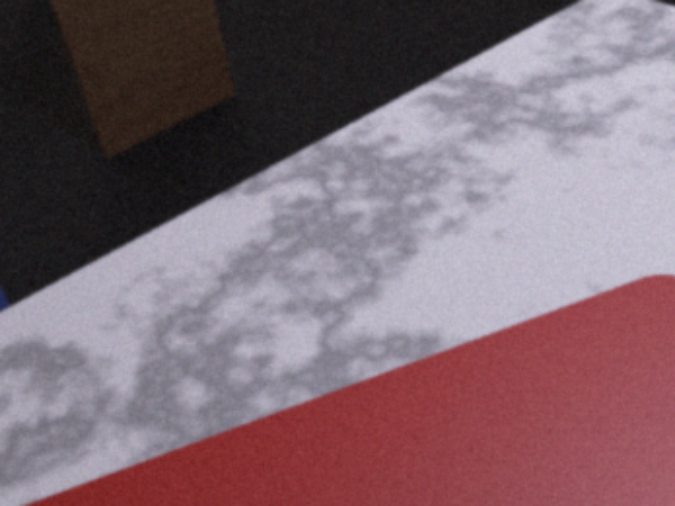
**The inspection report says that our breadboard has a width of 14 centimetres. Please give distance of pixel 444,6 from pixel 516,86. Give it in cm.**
225.4 cm

